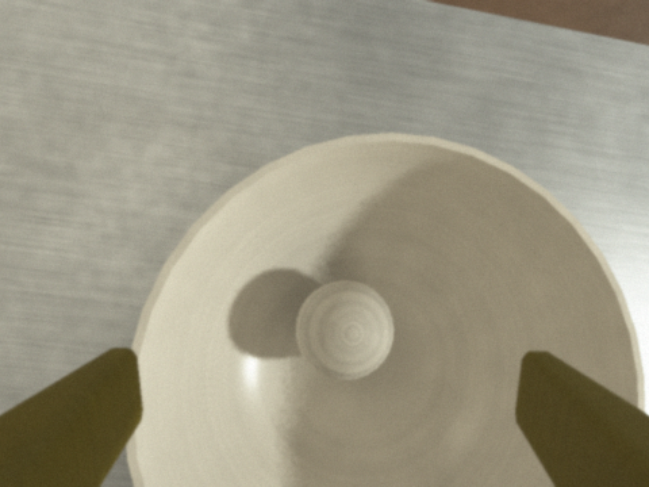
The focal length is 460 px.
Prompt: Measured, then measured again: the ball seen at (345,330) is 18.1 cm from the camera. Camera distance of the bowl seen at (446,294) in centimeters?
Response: Approx. 22.8 cm

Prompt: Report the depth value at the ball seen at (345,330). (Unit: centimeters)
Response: 18.1 cm

